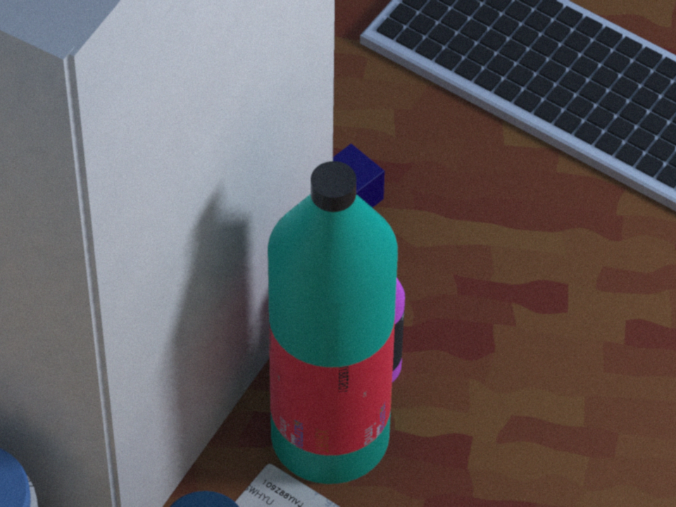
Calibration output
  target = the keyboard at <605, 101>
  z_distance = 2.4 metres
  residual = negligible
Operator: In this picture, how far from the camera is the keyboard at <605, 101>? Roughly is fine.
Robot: From what you told me, 2.4 metres.
